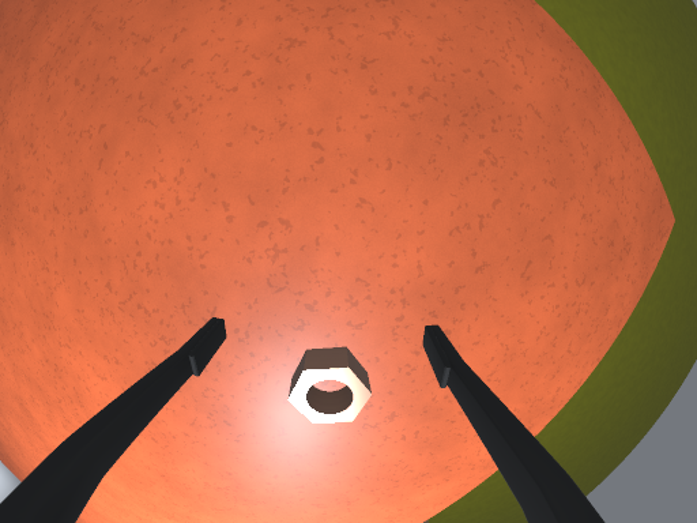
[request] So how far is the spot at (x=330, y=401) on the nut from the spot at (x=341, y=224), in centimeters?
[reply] 10 centimeters.
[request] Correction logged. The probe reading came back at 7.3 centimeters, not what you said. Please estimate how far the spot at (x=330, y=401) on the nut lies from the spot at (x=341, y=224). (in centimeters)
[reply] 7.3 centimeters.
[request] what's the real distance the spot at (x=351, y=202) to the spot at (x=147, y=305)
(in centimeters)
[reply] 9.7 centimeters.
